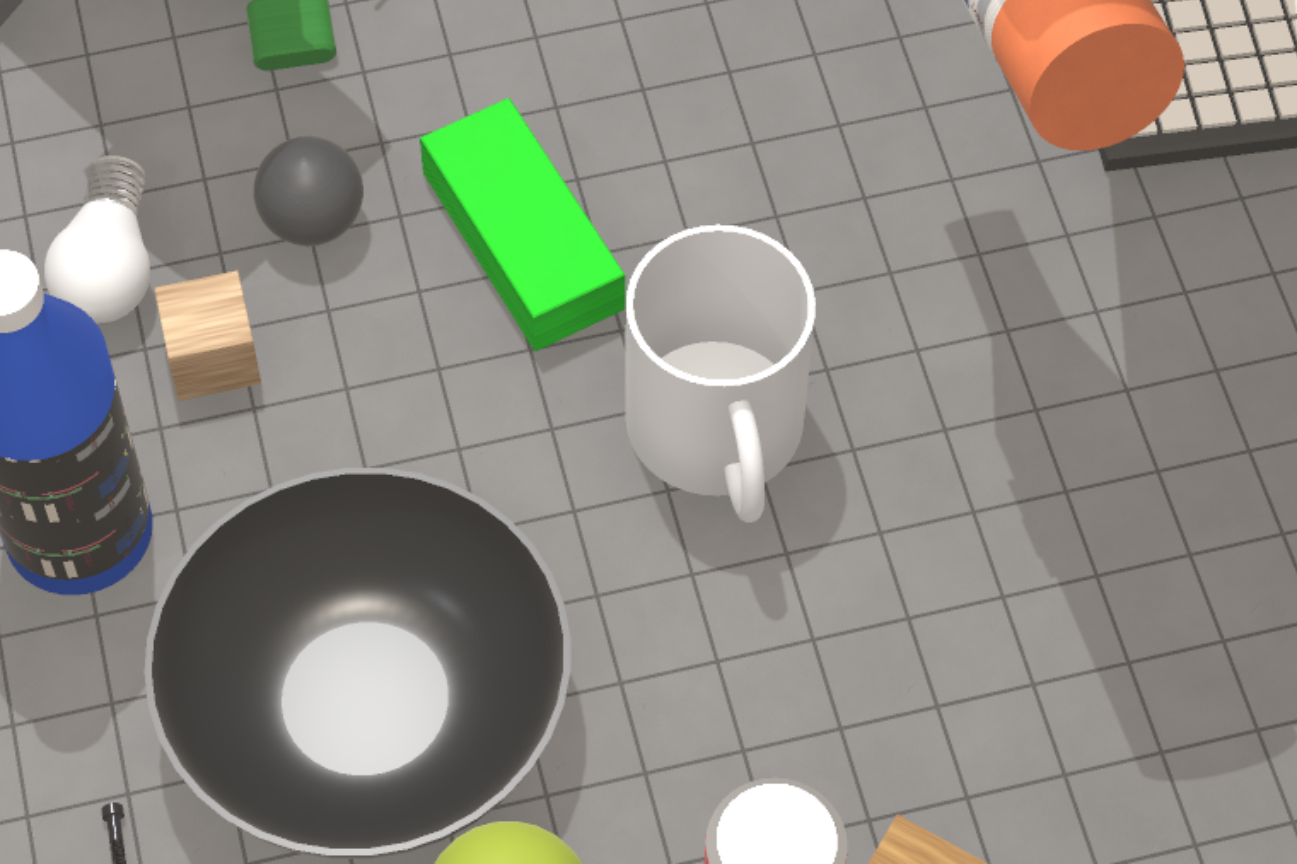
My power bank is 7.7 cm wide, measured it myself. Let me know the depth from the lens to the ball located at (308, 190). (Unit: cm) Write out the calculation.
Physical size ≈ 5.0 cm
Edge pixels: (253, 191), (362, 191)
Apparent size = 362 - 253 = 109 px
Focal length ≈ 3120 px
Depth = focal length × physical size / apparent size = 3120 × 5.0 / 109 = 143.1 cm
